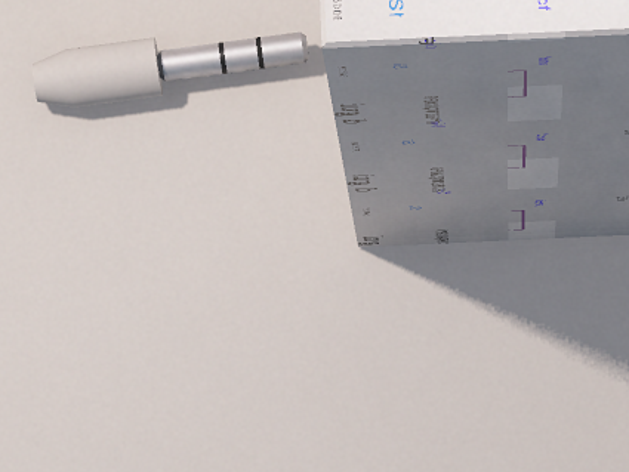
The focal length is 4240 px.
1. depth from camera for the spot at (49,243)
approx. 33.4 inches
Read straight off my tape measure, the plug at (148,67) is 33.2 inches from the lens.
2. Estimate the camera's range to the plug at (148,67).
33.2 inches
